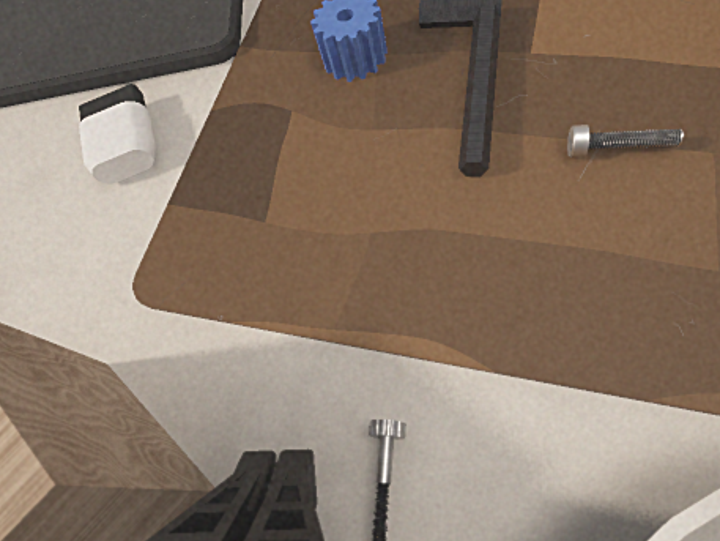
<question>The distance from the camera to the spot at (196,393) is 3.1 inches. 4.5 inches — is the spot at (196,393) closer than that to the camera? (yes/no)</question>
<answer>Yes</answer>
